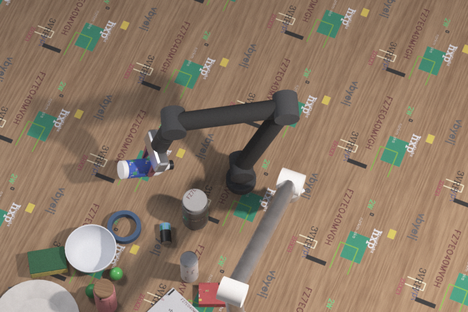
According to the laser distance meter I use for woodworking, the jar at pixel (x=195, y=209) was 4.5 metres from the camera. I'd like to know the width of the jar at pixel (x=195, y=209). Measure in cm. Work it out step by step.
Distance from the camera = 450.0 cm (your figure)
Edges: (181, 209), (208, 209)
Size in the image = 208 - 181 = 27 px
Focal length: about 1520 px
Physical size = distance from the camera * size in the image / focal length = 450.0 * 27 / 1520 = 8.0 cm
